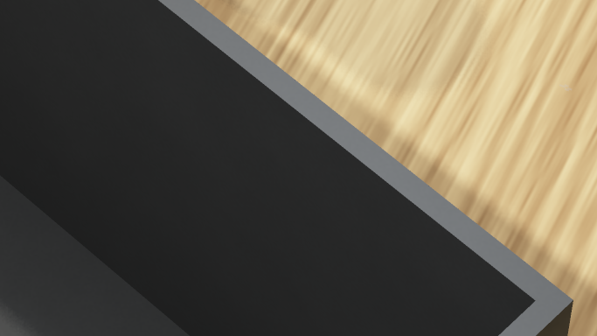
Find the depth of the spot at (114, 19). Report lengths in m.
0.604

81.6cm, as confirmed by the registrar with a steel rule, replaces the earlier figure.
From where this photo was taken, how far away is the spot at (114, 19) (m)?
0.816

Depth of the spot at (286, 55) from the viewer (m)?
0.978

